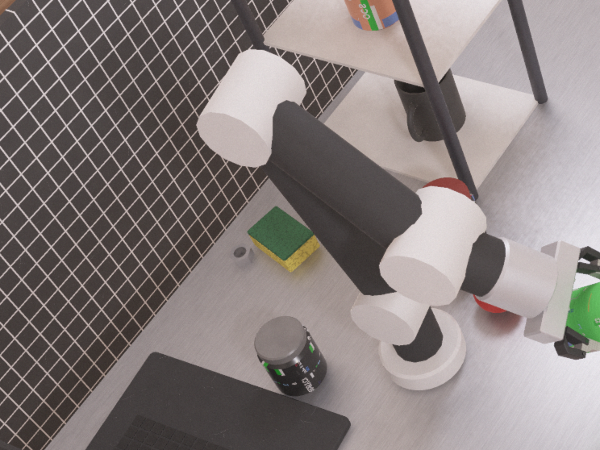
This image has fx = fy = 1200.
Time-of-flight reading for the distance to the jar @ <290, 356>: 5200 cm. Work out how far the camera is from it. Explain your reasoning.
5200 cm can't be right, so I'll go by the picture.
Actual size ≈ 11.1 cm
Edges: (269, 321), (310, 390)
Apparent size = √((310 − 269)² + (390 − 321)²) = 80 px
Depth = focal length × actual size ÷ apparent size = 1200 × 11.1 ÷ 80 = 166.5 cm
